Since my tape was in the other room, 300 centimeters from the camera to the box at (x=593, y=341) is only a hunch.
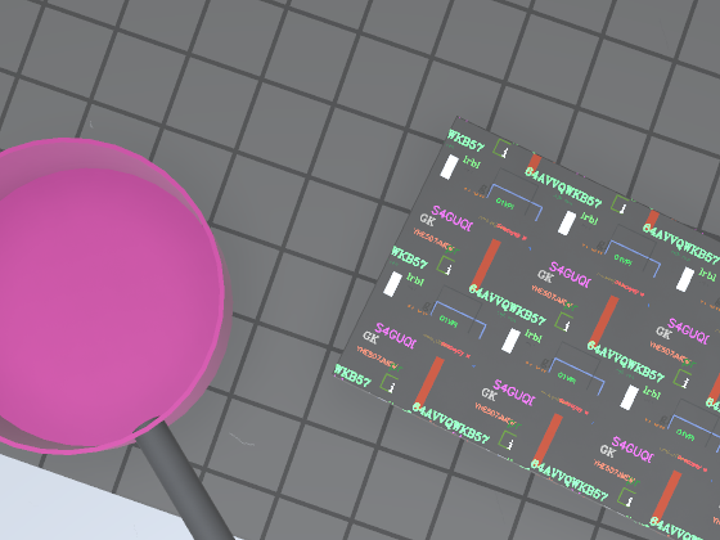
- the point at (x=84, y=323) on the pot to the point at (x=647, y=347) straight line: 38 centimeters.
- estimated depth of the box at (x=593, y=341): 157 centimeters.
